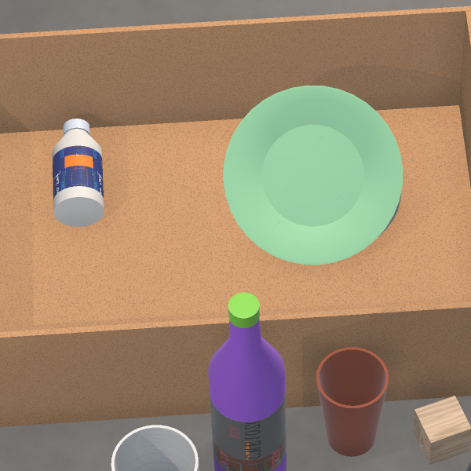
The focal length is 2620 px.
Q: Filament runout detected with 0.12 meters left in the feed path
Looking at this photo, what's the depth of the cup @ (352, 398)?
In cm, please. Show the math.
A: Physical span ~ 6.4 cm
Opposite edges: (320, 401), (383, 401)
Span in pixels = 383 - 320 = 63 px
Depth = focal length * physical span / span in pixels = 2620 * 6.4 / 63 = 266.2 cm
